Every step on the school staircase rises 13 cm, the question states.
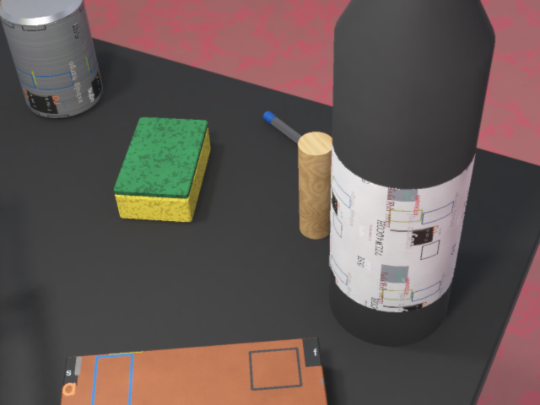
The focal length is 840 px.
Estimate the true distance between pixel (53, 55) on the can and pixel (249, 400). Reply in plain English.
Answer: They're about 37.5 cm apart.
